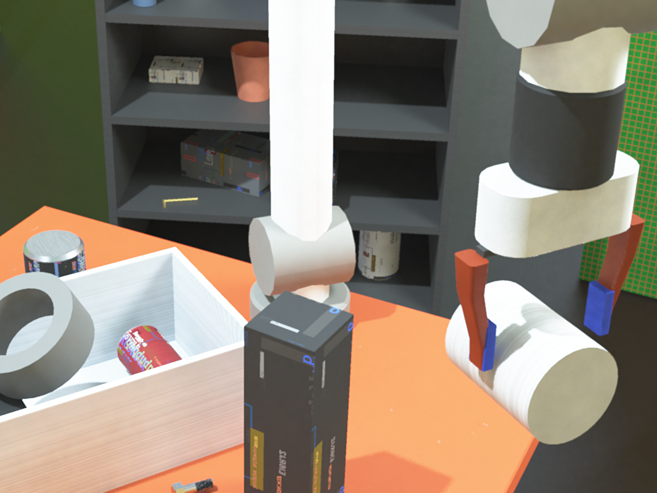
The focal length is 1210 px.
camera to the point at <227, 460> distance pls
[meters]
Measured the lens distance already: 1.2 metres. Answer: 1.2
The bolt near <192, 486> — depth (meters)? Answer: 1.147
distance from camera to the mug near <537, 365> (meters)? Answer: 0.843
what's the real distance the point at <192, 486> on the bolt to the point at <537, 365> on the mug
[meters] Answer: 0.434
